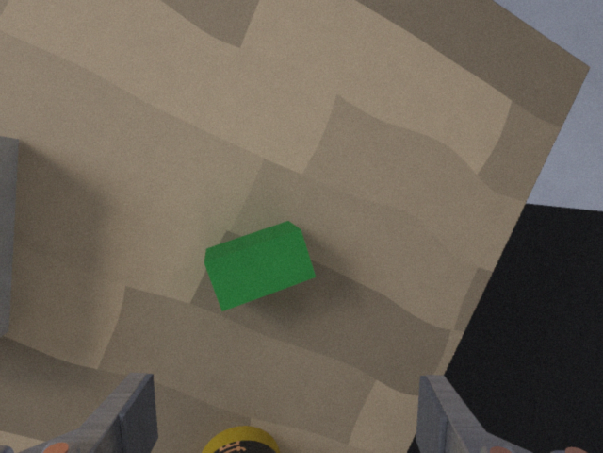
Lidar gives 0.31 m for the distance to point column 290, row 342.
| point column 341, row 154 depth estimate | 0.298 m. |
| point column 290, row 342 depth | 0.31 m. |
